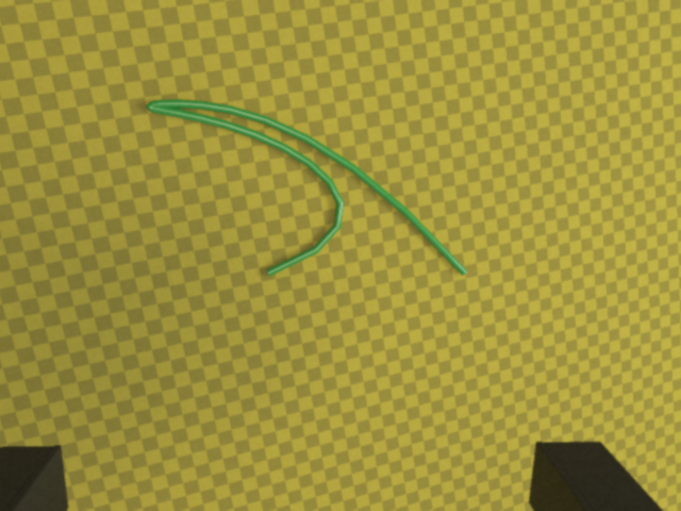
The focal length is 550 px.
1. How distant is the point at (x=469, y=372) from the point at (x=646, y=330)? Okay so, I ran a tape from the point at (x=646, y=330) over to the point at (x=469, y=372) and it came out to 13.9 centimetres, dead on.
13.9 centimetres.
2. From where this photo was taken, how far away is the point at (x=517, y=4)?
33.7 centimetres.
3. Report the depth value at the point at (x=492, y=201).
35.4 centimetres.
